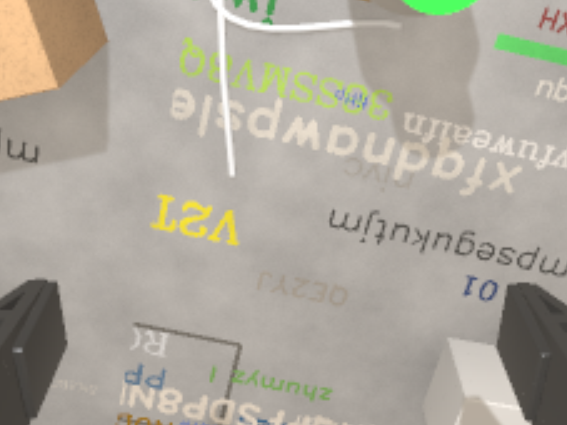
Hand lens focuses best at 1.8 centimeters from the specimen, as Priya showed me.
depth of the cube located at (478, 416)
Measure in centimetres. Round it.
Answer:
That's 36 centimeters.
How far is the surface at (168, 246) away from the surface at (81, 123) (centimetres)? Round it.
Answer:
~8 centimeters
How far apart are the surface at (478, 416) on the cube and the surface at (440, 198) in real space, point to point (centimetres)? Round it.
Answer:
About 11 centimeters.
